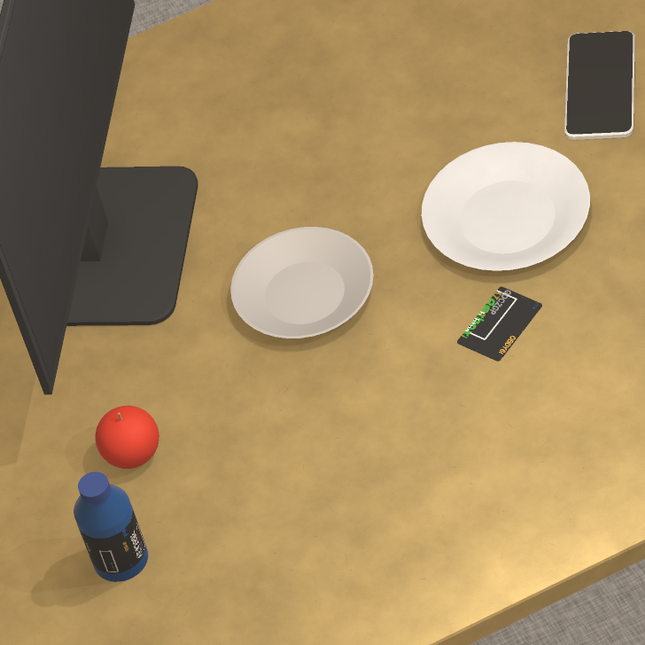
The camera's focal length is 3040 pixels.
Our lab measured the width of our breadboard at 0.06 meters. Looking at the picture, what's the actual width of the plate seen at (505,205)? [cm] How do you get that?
Depth ≈ 324.8 cm
Edges: (422, 222), (588, 189)
Size in the image = √((588 - 422)² + (222 - 189)²) = 169 px
Physical size = depth · size in the image / focal length = 324.8 · 169 / 3040 = 18.1 cm
